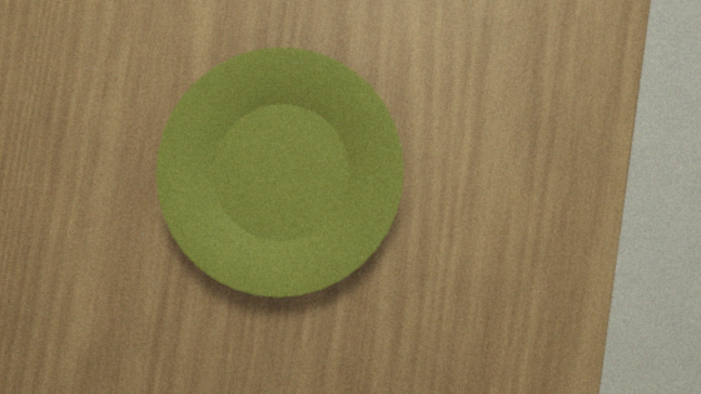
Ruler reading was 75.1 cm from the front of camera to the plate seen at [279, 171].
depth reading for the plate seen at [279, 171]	75.1 cm.
